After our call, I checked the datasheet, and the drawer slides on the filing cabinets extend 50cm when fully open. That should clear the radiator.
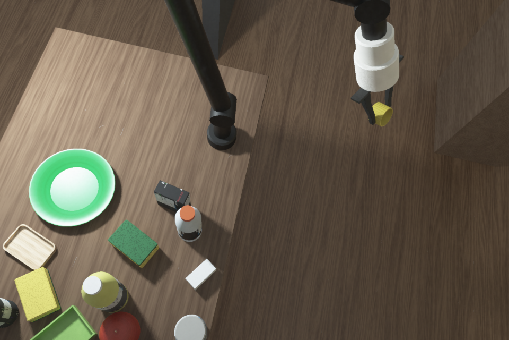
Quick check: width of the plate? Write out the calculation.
Distance from the camera ≈ 98.2 cm
Edge pixels: (29, 187), (114, 187)
Size in the image = 114 − 29 = 85 px
Focal length ≈ 440 px
True size = distance from the camera × size in the image / focal length = 98.2 × 85 / 440 = 19.0 cm
